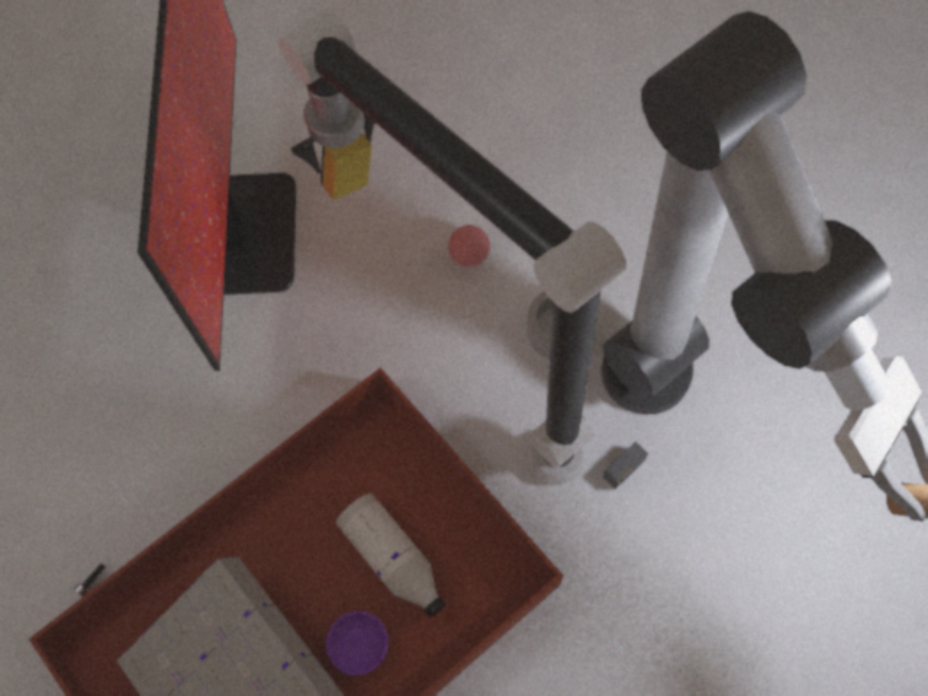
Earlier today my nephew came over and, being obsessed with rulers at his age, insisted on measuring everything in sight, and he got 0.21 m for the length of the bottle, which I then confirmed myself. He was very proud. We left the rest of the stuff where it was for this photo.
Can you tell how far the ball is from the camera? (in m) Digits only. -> 1.8
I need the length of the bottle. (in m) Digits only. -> 0.21
